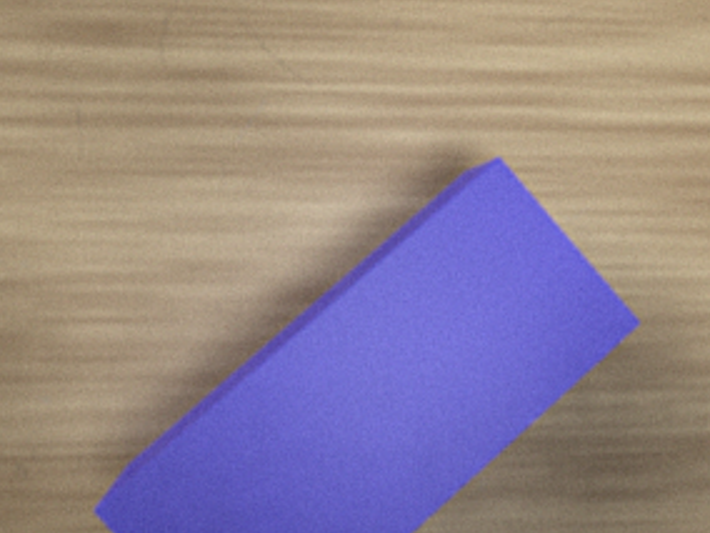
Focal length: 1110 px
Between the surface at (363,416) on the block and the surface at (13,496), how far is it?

3.4 inches

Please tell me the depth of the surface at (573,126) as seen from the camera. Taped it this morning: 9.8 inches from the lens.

9.8 inches

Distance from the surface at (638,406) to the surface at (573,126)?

2.6 inches

